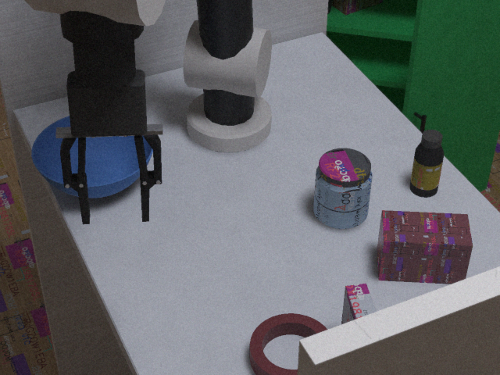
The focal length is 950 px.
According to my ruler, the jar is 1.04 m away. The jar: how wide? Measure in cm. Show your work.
Depth ≈ 104.0 cm (given)
Edge pixels: (314, 186), (371, 190)
Size in the image = sqrt((371 - 314)^2 + (190 - 186)^2) = 57 px
Actual size = depth * size in the image / focal length = 104.0 * 57 / 950 = 6.2 cm
